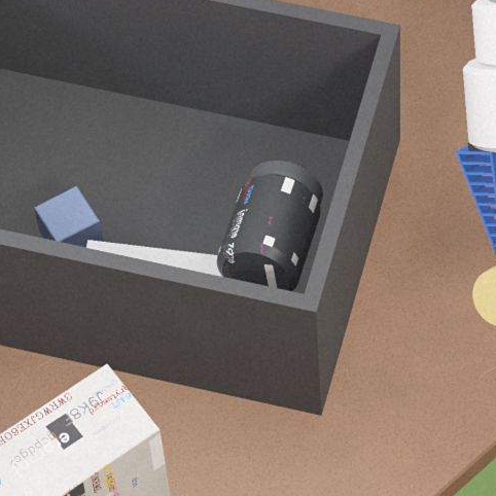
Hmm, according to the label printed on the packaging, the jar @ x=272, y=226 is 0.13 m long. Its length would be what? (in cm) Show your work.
True size = 13.0 cm (given)
So the length is 13.0 cm.
